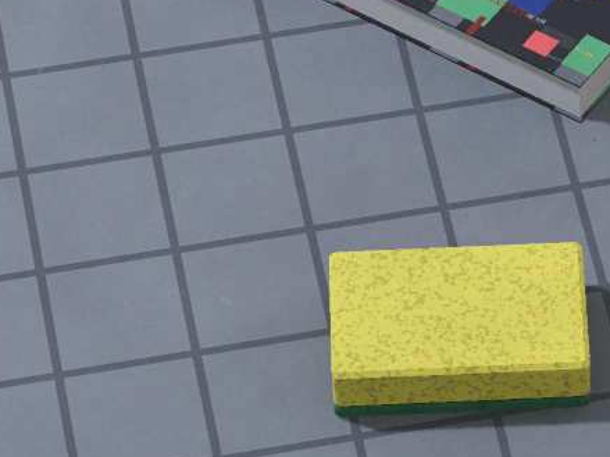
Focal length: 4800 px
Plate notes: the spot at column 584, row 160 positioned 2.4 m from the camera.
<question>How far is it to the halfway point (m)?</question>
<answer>1.2 m</answer>
